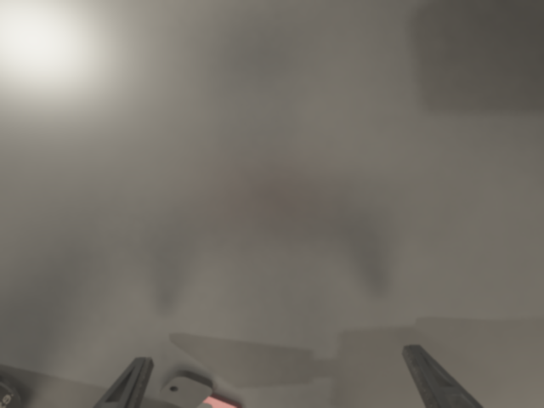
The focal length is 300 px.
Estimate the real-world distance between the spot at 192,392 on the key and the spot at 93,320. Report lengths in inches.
Measured point to point, the spot at 192,392 on the key and the spot at 93,320 are 2.2 inches apart.
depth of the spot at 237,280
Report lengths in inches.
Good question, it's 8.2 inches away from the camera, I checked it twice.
The distance between the lens and the spot at 237,280 is 8.2 inches.
